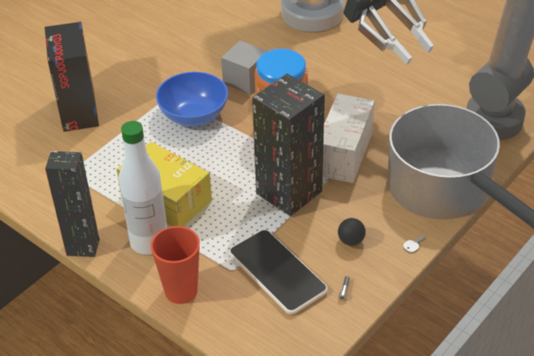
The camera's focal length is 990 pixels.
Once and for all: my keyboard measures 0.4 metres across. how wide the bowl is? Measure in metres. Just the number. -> 0.12
